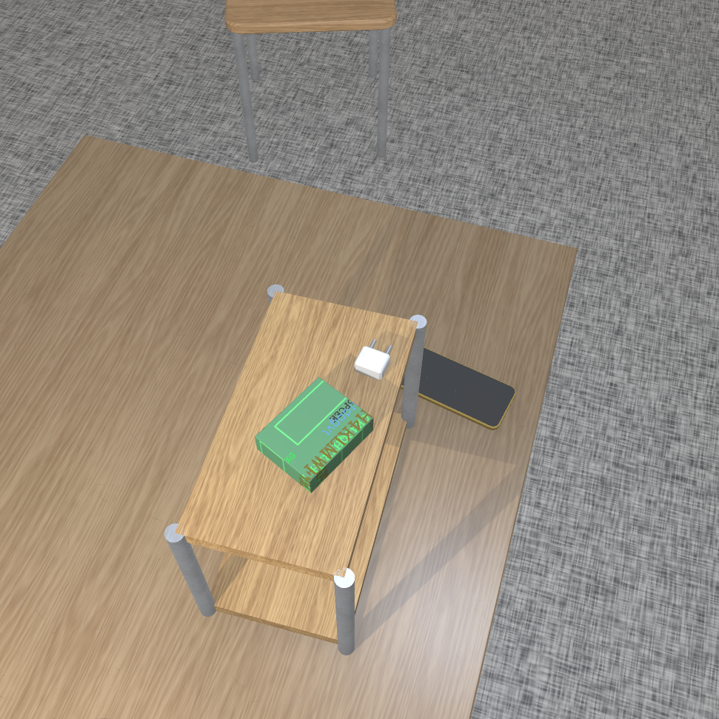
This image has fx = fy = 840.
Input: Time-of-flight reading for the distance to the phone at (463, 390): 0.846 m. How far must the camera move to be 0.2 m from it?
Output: That would be 0.646 m.
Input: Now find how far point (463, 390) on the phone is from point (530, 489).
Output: It comes to 0.593 m.
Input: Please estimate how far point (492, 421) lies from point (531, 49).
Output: Straight line: 1.488 m.
